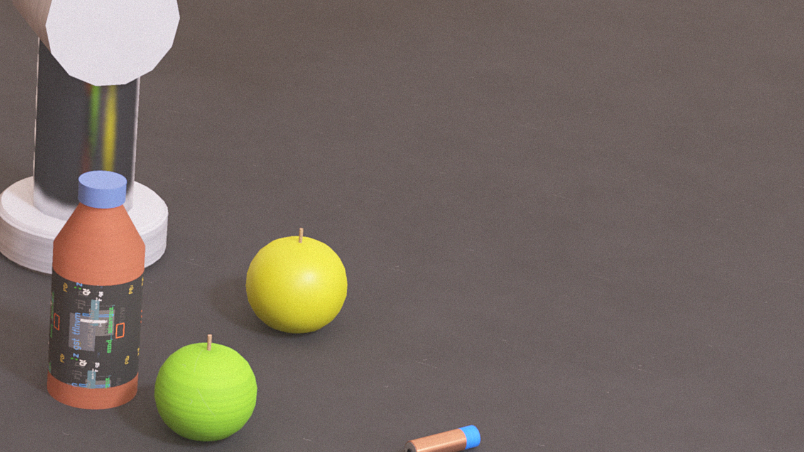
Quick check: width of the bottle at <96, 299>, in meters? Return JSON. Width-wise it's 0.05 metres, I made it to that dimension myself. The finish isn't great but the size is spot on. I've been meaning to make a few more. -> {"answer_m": 0.05}
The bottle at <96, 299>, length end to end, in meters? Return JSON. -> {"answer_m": 0.13}
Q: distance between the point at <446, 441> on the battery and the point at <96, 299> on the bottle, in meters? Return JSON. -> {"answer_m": 0.21}
